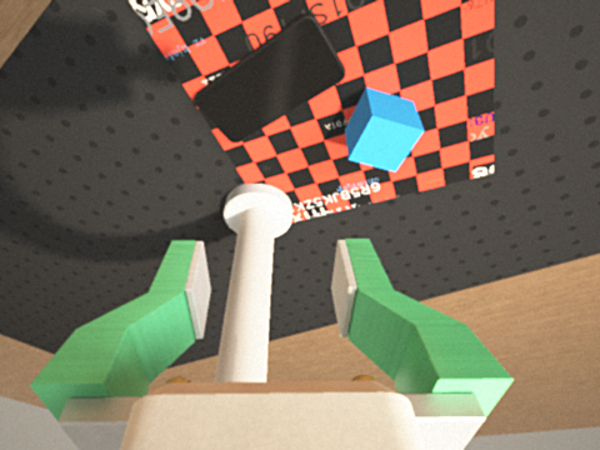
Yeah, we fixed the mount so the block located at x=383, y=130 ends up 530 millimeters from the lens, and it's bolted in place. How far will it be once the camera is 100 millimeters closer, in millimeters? 430 millimeters
